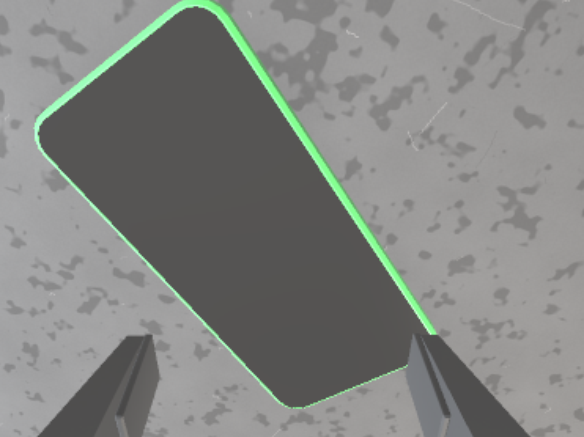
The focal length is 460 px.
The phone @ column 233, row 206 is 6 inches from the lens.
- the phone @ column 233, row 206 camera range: 6 inches
